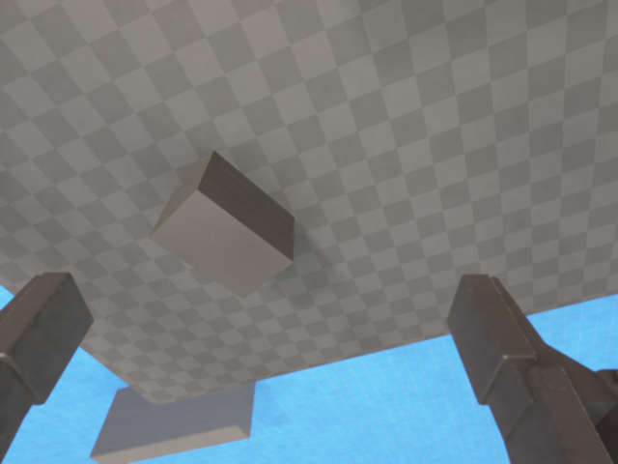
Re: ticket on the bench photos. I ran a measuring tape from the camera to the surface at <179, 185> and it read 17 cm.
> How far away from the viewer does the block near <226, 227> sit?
approximately 14.4 cm
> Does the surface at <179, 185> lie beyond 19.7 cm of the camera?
no
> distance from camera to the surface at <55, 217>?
approximately 18 cm
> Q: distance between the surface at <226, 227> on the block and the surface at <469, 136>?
approximately 11 cm
